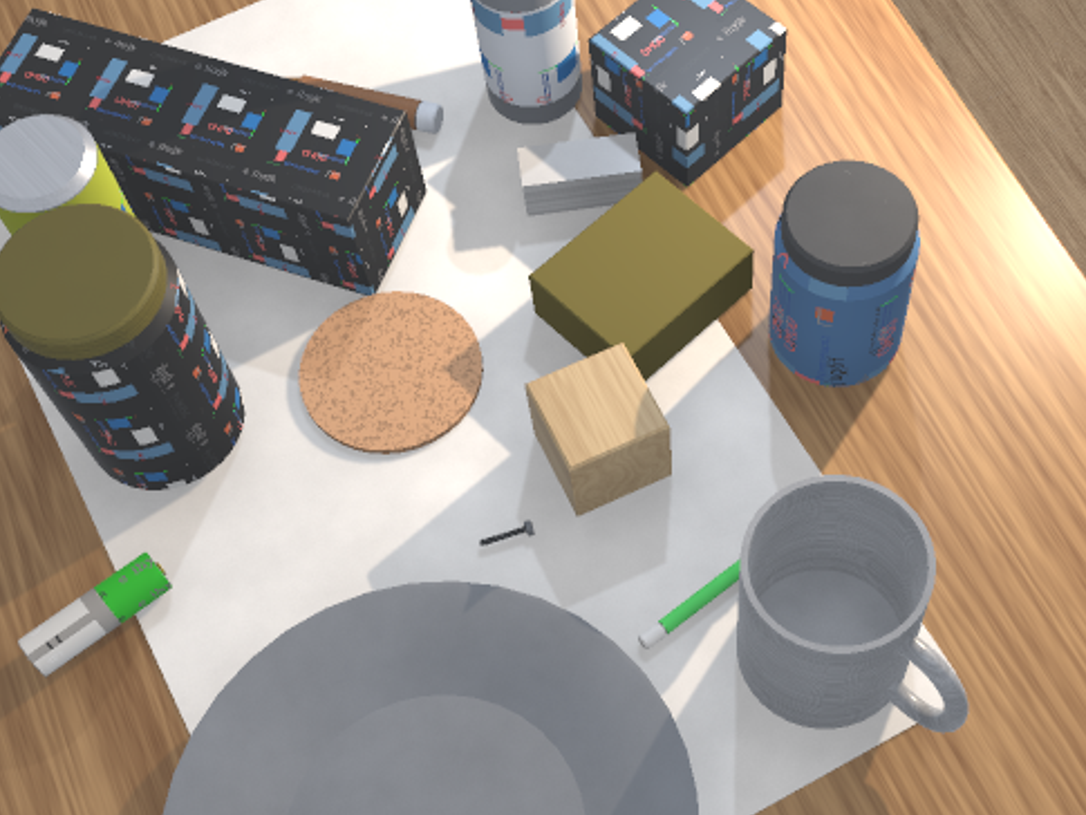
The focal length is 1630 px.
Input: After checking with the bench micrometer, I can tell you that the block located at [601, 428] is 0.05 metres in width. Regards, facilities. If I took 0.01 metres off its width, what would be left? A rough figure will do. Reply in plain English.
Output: That comes to 0.04 metres.
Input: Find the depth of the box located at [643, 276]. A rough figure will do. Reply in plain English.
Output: The box located at [643, 276] is at a depth of 0.71 metres.
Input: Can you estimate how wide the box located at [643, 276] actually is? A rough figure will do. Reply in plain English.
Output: The physical width of the box located at [643, 276] comes out to 0.08 metres.
